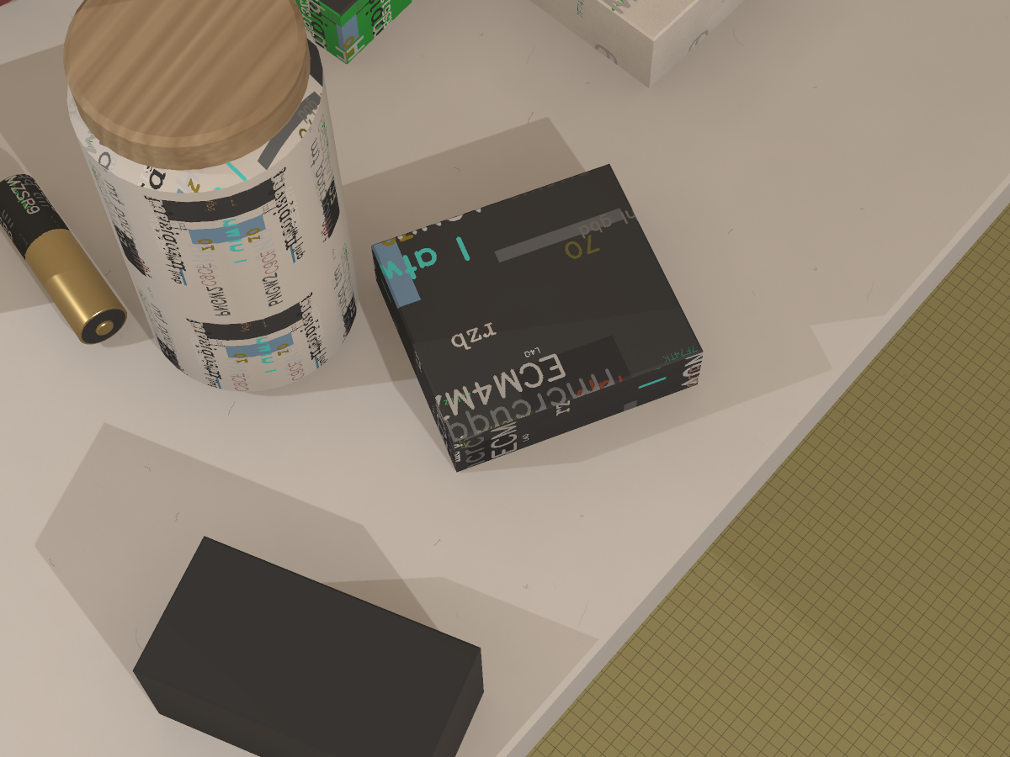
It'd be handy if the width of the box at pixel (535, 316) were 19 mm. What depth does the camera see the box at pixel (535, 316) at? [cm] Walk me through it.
Physical size: about 8.8 cm
Endpoints: (409, 360), (661, 268)
Apparent size = sqrt((661 - 409)^2 + (360 - 268)^2) = 268 px
Focal length: about 1880 px
Depth = focal length * physical size / apparent size = 1880 * 8.8 / 268 = 61.7 cm
